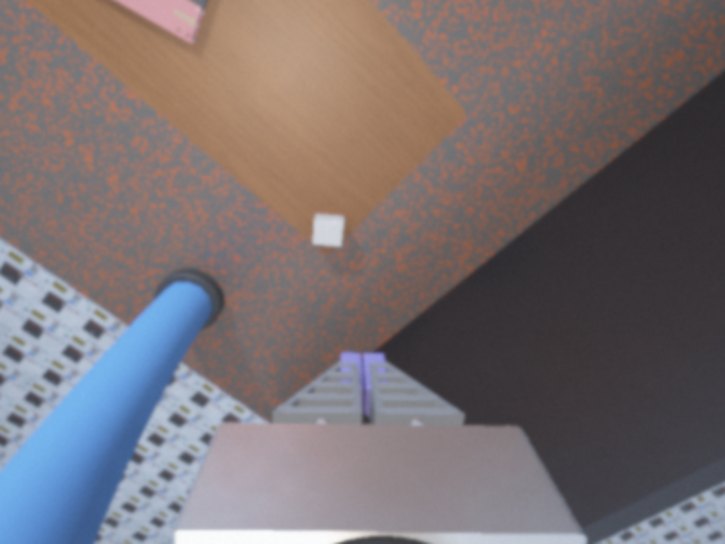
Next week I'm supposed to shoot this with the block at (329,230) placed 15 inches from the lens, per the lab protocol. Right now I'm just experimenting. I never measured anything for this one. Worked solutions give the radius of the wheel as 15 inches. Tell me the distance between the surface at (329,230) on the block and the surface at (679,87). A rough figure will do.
around 17 inches
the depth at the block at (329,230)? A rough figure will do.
around 18 inches
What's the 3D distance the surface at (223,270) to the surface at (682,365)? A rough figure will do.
around 19 inches
